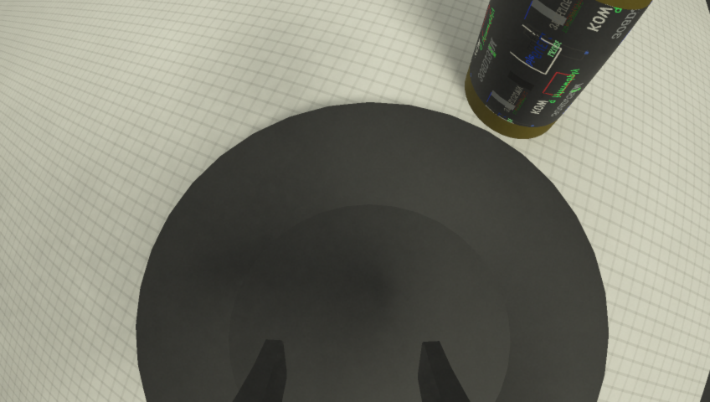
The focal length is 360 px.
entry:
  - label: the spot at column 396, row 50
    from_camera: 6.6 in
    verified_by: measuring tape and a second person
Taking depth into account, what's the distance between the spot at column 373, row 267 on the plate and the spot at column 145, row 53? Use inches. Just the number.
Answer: 7.2
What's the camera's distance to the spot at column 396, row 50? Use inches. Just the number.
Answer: 6.6
